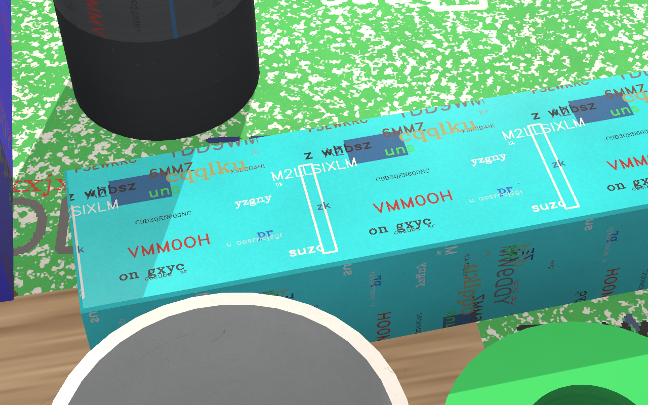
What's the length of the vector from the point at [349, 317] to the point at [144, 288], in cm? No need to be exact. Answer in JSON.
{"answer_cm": 6}

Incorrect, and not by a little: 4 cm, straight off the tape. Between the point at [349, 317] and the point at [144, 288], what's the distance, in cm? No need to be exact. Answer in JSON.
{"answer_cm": 4}

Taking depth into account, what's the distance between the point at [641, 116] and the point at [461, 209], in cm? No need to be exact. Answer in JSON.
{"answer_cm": 4}

